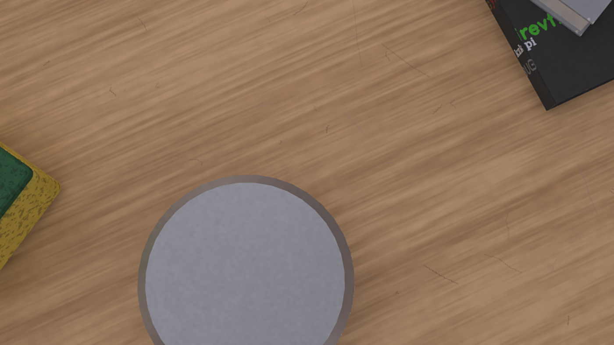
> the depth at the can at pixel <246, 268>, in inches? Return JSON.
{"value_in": 10.6}
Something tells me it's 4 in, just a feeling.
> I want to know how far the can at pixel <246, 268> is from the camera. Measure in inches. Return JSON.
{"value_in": 10.6}
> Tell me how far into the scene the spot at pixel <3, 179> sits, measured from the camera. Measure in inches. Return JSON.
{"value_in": 10.7}
